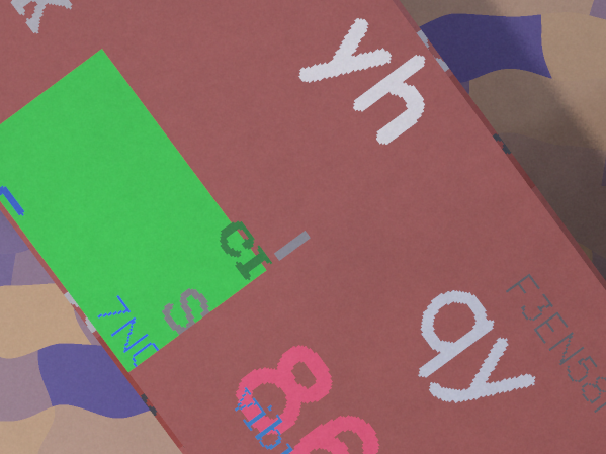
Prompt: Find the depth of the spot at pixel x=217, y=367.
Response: 12.4 inches.

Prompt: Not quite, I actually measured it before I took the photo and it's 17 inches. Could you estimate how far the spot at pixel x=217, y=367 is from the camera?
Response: 17 inches.

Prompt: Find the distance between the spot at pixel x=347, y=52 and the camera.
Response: 16.9 inches.

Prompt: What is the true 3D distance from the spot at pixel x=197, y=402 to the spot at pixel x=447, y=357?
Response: 1.8 inches.

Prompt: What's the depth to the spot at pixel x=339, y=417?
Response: 17 inches.

